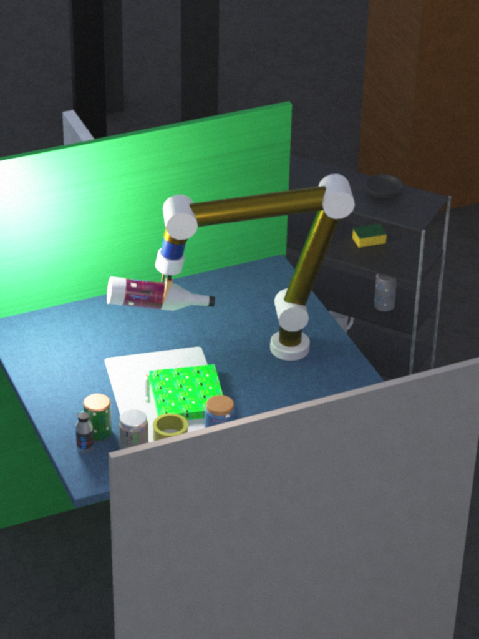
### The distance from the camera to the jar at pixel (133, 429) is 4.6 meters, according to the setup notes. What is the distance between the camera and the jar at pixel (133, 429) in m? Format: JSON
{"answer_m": 4.6}

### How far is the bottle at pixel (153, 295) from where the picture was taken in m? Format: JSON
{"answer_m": 4.89}

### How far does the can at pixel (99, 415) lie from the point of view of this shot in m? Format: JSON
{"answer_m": 4.69}

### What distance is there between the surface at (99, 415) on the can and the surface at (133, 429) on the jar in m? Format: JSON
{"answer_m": 0.14}

